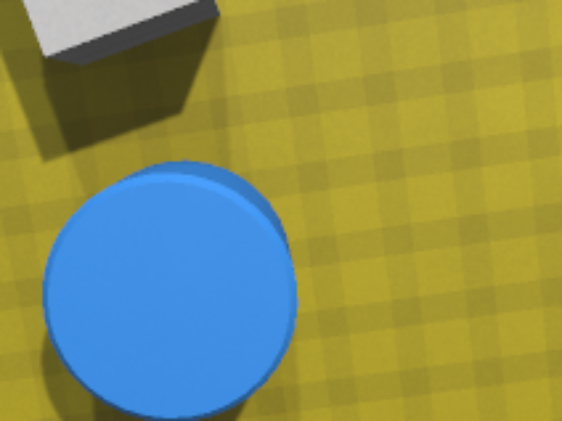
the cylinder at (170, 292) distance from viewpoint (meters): 0.104
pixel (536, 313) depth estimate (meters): 0.131
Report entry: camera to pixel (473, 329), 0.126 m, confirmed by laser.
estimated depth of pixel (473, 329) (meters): 0.126
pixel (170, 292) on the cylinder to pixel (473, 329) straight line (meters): 0.052
